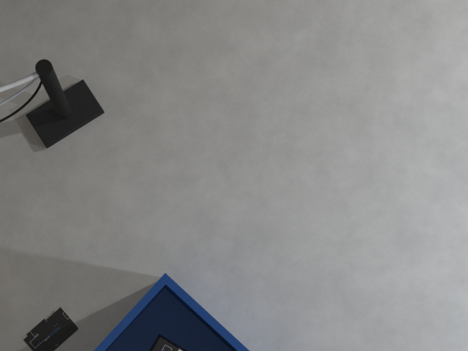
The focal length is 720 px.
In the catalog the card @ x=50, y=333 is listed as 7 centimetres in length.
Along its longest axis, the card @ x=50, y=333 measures 7 centimetres.
